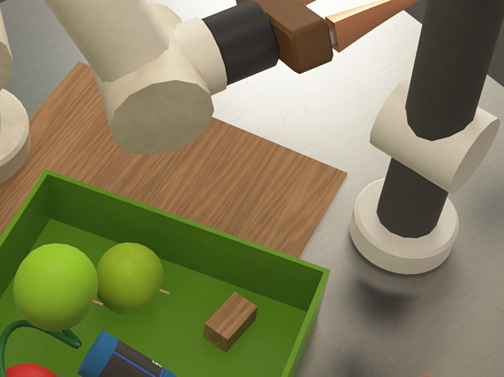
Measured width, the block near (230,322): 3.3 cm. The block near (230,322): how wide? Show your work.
Real size = 3.3 cm (as stated)
No estimate is needed, so the answer is 3.3 cm.
